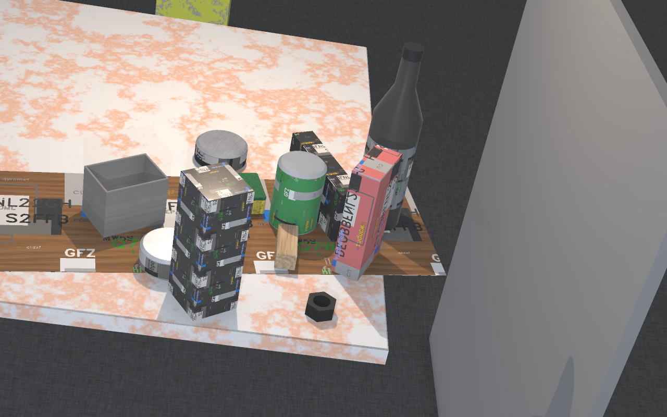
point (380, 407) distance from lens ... 2.5 m
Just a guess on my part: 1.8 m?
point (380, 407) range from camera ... 2.5 m
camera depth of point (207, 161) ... 1.8 m
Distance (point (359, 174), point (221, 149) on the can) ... 0.3 m
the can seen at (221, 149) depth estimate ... 1.8 m
